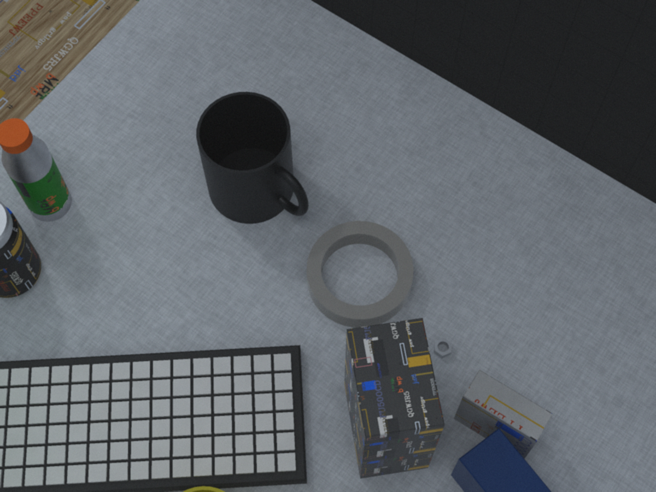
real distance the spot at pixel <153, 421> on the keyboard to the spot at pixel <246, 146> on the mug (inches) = 12
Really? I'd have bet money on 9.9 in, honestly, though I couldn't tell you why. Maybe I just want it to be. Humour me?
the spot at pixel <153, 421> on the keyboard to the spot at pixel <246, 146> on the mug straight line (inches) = 12
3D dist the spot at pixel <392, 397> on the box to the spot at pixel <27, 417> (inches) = 14.2
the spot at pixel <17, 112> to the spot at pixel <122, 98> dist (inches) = 46.5
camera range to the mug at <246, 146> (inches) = 43.3
